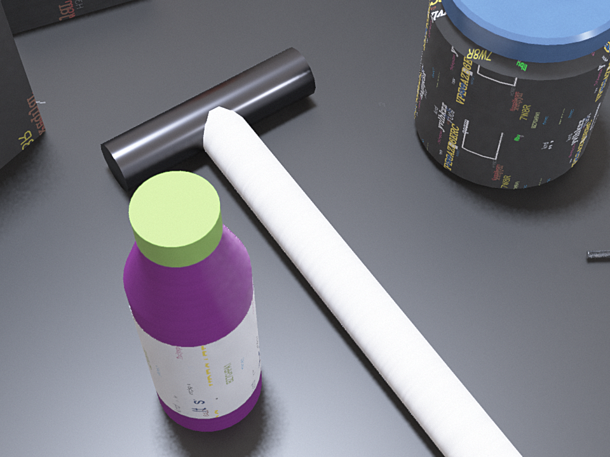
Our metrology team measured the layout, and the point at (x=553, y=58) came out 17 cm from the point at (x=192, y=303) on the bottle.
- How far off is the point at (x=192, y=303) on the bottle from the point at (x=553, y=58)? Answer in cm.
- From what you told me, 17 cm.
